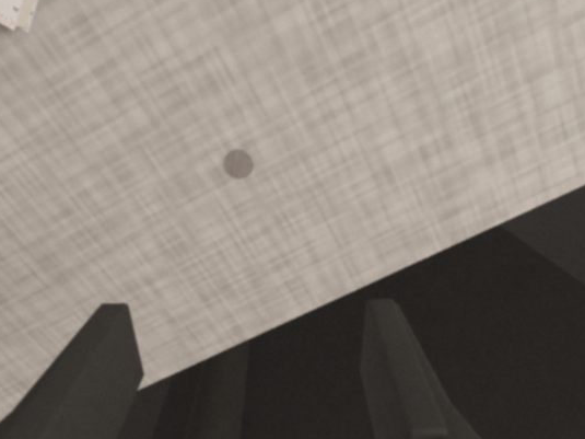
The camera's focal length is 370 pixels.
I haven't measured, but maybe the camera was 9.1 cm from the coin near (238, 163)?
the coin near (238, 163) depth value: 26.2 cm
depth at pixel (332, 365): 54 cm
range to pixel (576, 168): 27.6 cm
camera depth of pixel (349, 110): 25.3 cm
